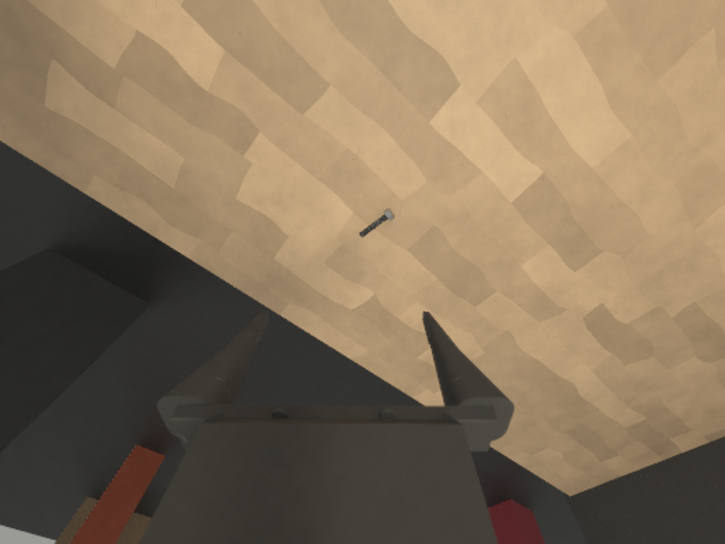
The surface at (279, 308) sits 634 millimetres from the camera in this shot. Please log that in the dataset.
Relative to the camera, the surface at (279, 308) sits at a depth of 634 millimetres.
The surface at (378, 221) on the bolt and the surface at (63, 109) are 502 millimetres apart.
